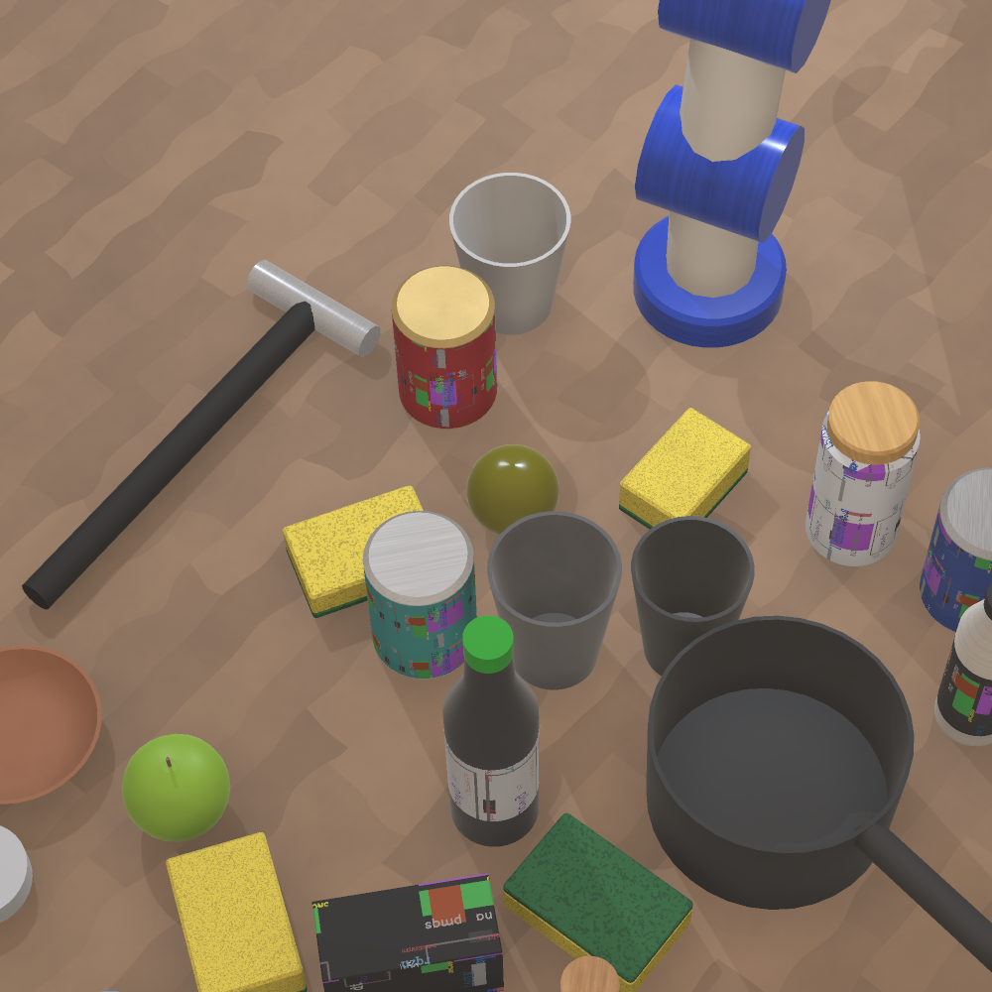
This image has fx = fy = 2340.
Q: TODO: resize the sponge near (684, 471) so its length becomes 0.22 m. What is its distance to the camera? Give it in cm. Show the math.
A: True size ≈ 9.2 cm
Edge pixels: (641, 523), (727, 431)
Size in pixels = √((727 − 641)² + (523 − 431)²) = 126 px
Distance = focal length × true size ÷ size in pixels = 2340 × 9.2 ÷ 126 = 170.9 cm
